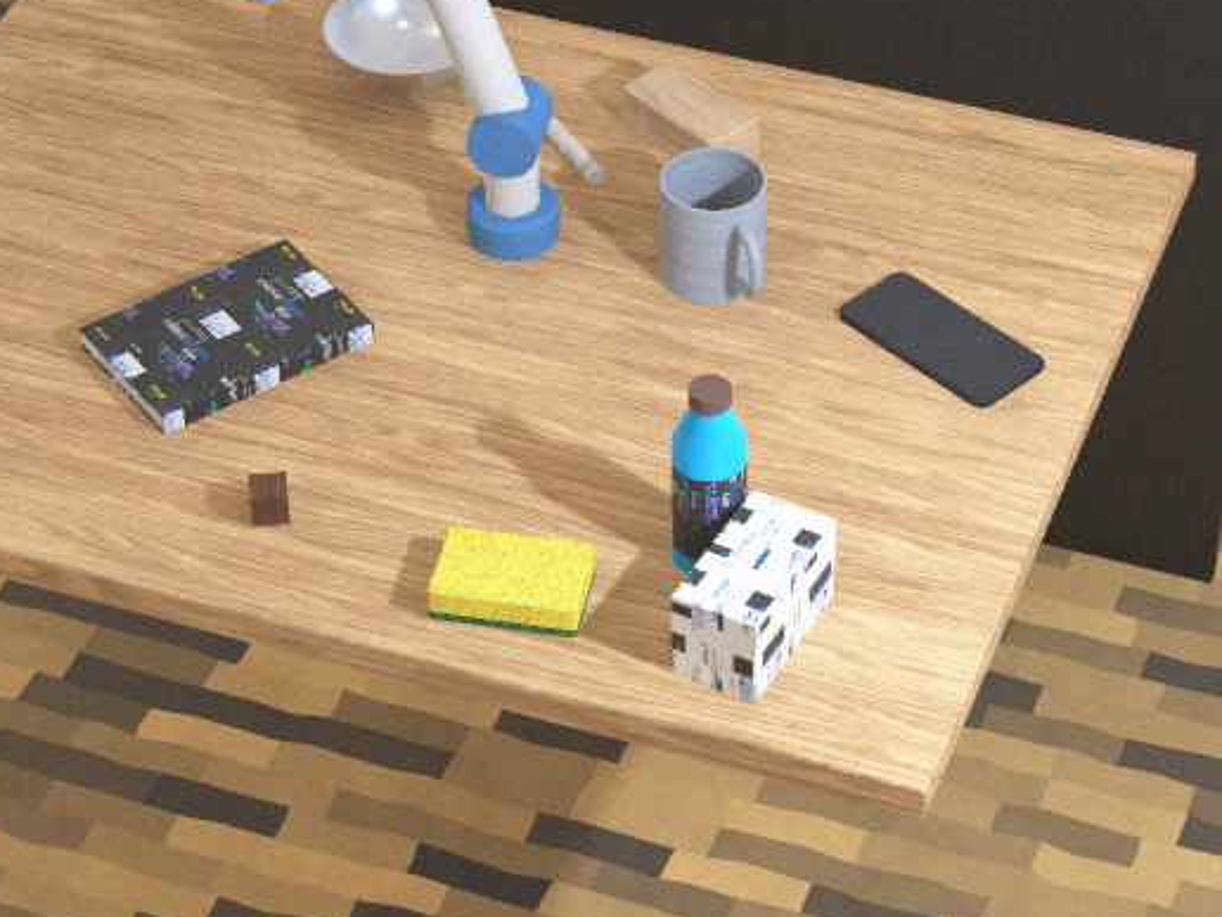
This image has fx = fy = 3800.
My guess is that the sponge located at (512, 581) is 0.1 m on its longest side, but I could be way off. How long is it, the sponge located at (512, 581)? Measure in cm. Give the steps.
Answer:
Depth ≈ 266.9 cm
Opposite edges: (433, 571), (588, 592)
Size in the image = sqrt((588 - 433)^2 + (592 - 571)^2) = 156 px
Real size = depth * size in the image / focal length = 266.9 * 156 / 3800 = 11.0 cm
